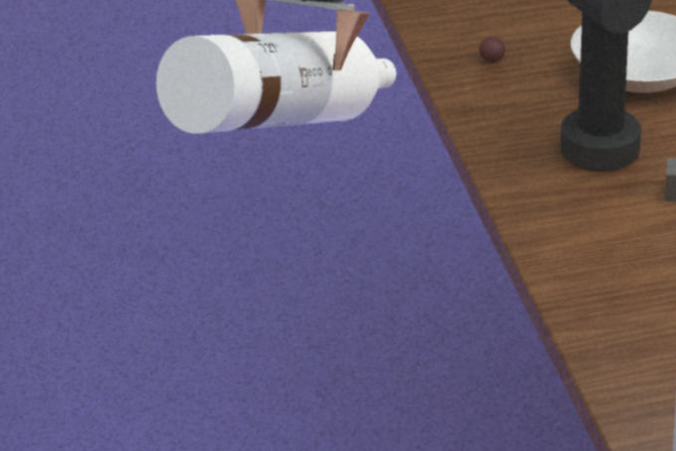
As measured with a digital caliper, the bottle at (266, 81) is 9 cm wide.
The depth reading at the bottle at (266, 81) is 229 cm.
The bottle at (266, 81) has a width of 9 cm.
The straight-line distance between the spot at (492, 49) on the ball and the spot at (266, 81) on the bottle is 61 cm.
